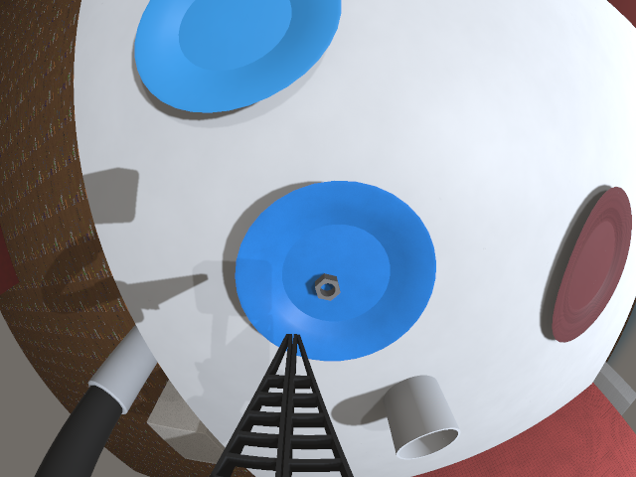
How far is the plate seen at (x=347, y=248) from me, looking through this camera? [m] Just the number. 0.208
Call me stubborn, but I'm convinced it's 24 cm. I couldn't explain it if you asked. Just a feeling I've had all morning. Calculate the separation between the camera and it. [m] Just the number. 0.208
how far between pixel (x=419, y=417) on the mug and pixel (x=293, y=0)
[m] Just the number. 0.41
